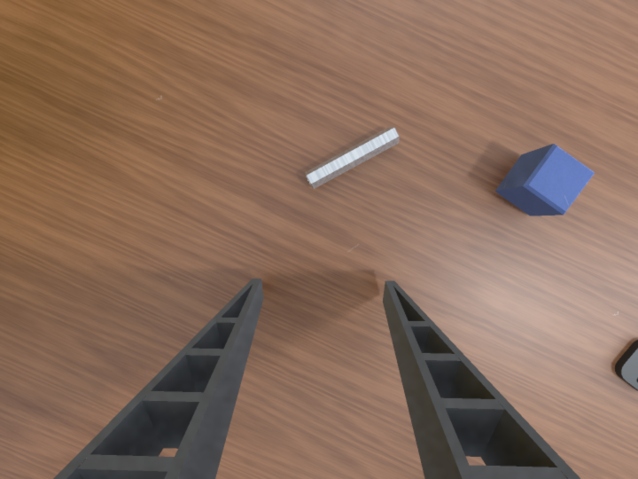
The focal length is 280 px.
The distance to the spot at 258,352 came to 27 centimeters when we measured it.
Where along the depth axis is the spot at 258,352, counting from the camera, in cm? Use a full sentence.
The distance from the camera to the spot at 258,352 is 27 centimeters.
